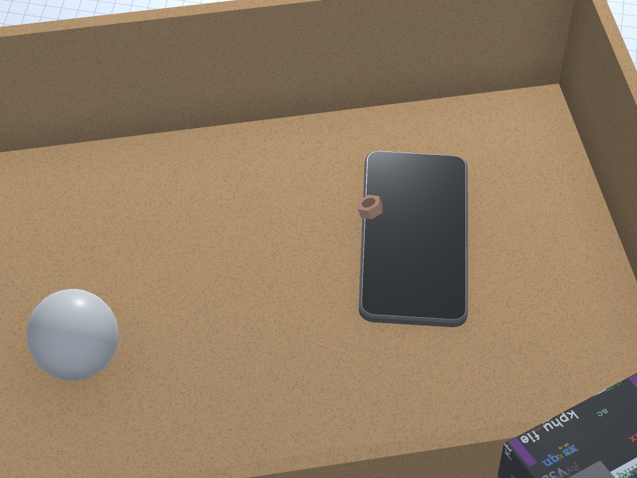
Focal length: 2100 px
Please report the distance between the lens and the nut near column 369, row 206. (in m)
1.51 m
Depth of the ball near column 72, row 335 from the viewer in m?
1.37 m
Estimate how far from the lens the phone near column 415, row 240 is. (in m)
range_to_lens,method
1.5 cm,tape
I think there's been a mix-up: it looks like 1.5 m, not 1.5 cm.
